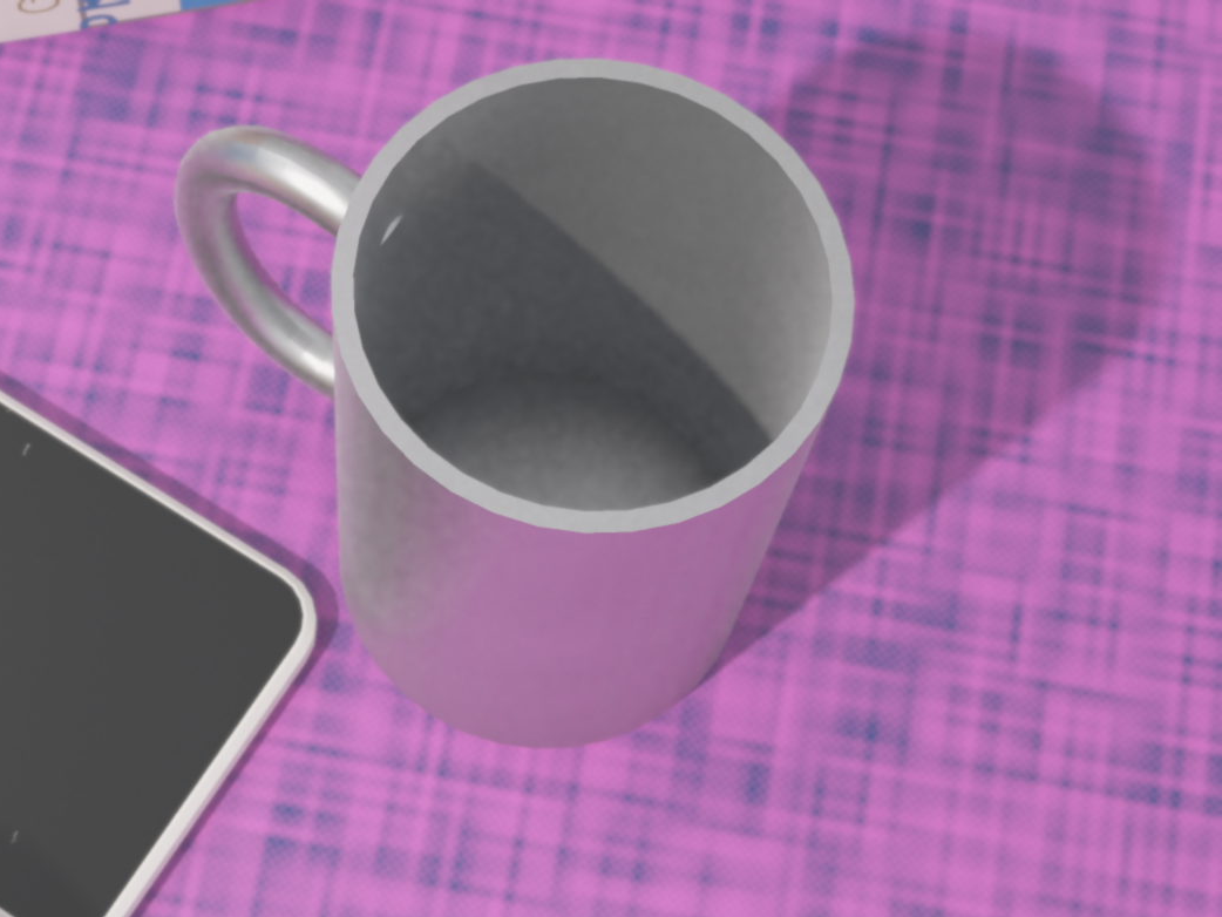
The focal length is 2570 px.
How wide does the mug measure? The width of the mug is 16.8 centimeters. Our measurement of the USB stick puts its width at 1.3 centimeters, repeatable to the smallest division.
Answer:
That's given as 16.8 centimeters.
